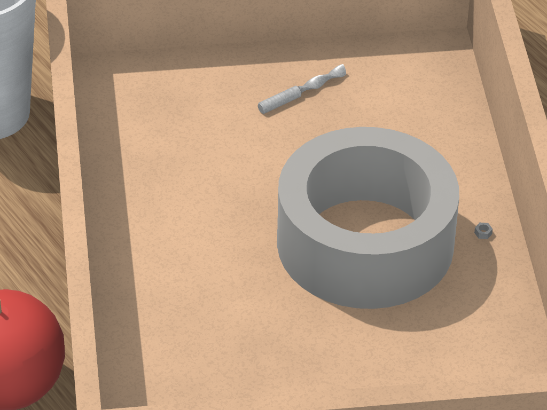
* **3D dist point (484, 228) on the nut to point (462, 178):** 0.05 m
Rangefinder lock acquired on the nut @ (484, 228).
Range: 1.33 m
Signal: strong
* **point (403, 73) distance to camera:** 1.43 m
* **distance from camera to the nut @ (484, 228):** 1.33 m
